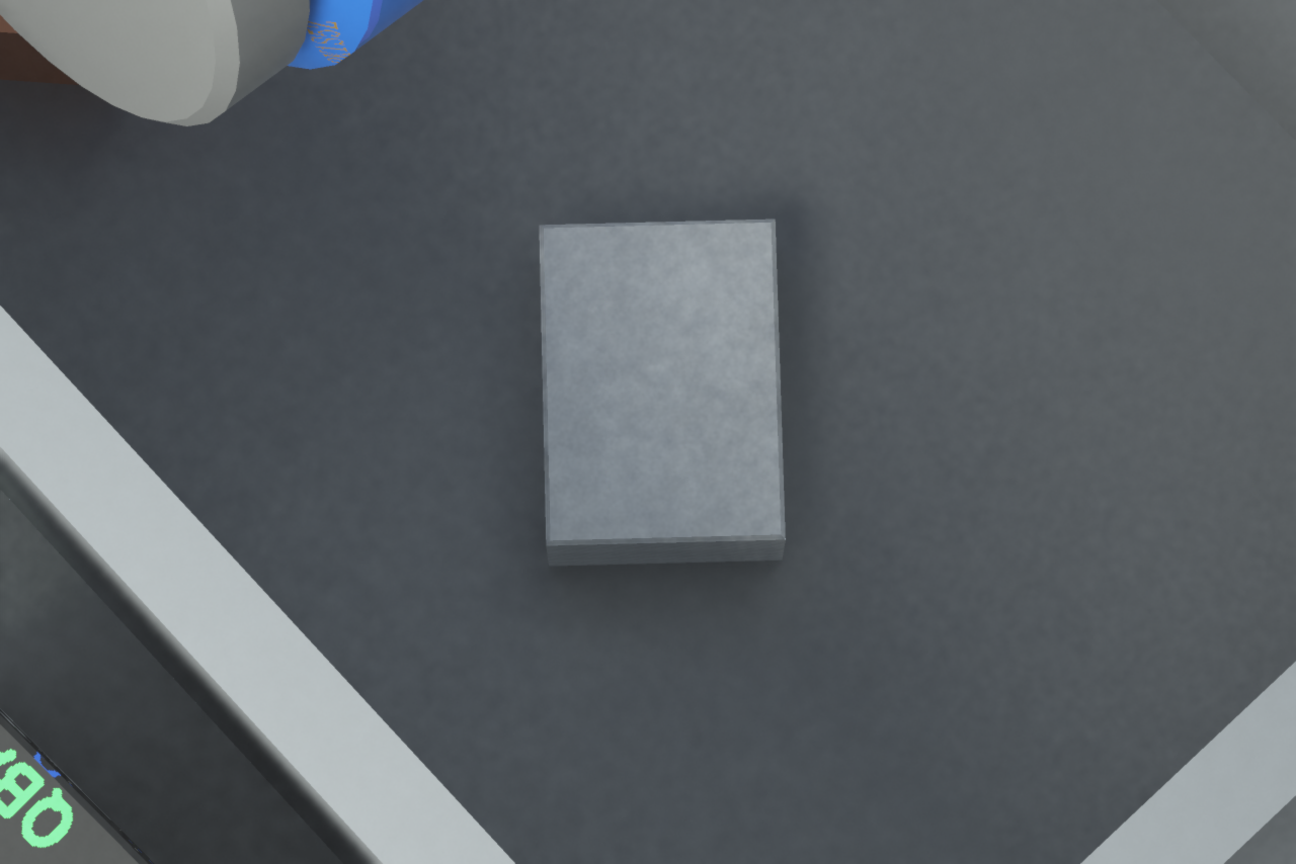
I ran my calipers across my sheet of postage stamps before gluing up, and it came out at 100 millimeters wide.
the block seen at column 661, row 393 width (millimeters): 36
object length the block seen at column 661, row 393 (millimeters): 53
